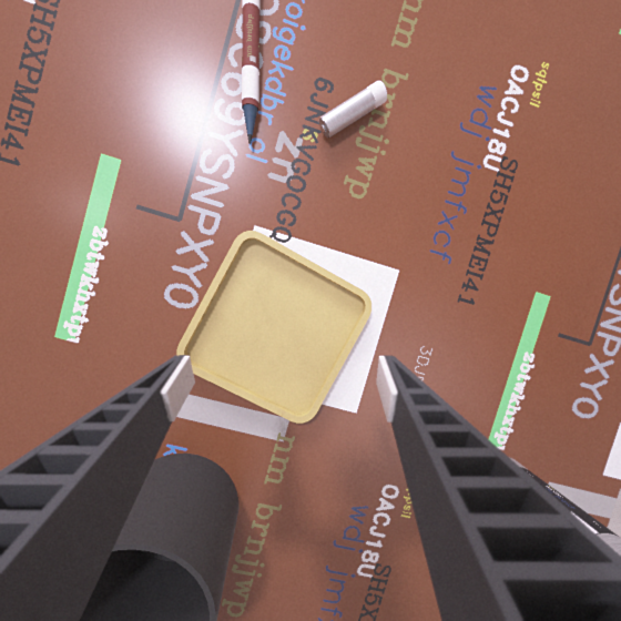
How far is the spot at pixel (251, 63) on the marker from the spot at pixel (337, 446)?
28.6 centimetres.
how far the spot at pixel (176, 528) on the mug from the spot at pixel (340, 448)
12.5 centimetres.
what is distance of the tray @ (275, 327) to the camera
22.9 centimetres.
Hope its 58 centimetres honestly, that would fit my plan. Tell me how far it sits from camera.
22.9 centimetres.
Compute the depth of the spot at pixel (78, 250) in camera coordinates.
21.6 centimetres.
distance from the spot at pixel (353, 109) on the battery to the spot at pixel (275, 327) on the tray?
16.5 centimetres.
